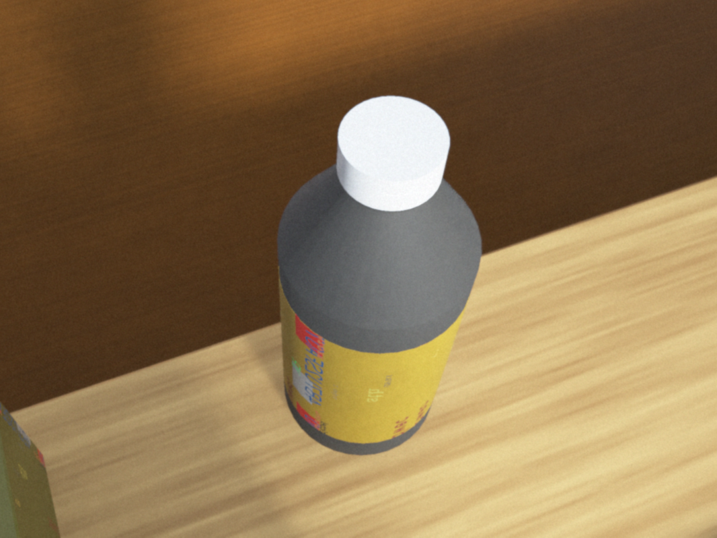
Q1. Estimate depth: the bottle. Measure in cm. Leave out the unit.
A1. 24.1

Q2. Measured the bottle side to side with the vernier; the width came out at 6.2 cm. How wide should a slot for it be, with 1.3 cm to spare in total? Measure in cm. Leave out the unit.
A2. 7.5

